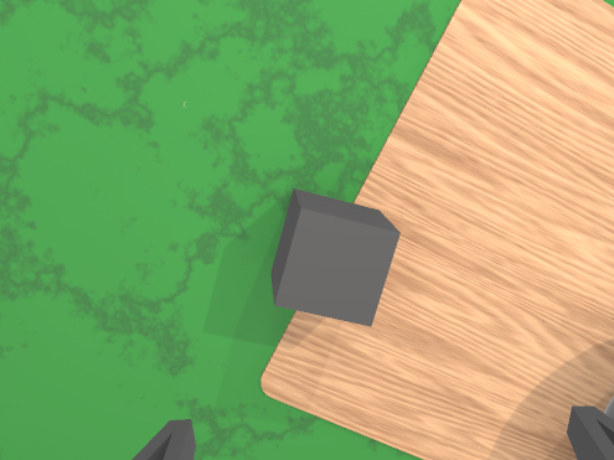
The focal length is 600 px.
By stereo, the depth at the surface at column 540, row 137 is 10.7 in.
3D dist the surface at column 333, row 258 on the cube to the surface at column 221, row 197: 2.5 in.
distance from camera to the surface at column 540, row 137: 10.7 in.
